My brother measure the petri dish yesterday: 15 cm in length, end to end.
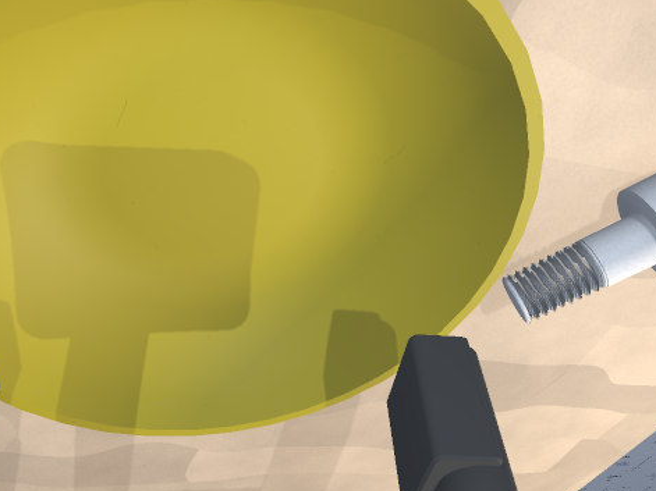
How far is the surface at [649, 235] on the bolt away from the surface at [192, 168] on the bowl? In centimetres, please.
Around 12.4 cm, point to point.
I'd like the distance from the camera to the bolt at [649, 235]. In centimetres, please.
The camera is 16.5 cm from the bolt at [649, 235].
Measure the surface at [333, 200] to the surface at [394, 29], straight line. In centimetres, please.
It's about 4.9 cm.
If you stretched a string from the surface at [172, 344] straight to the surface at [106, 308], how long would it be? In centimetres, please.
About 2 cm.
